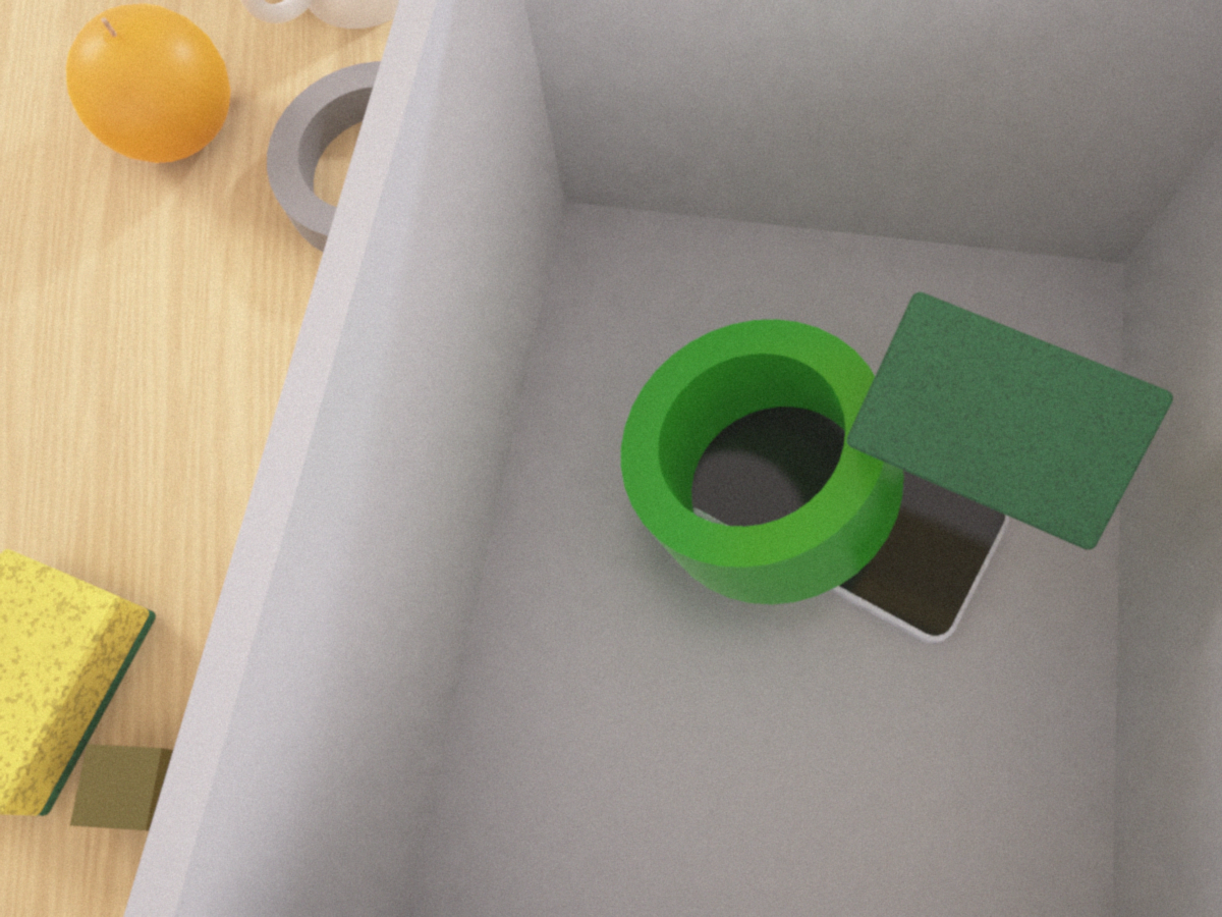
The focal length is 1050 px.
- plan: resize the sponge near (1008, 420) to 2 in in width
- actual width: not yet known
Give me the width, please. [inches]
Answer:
2.3
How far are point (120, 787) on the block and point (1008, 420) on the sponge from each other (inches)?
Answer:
14.7
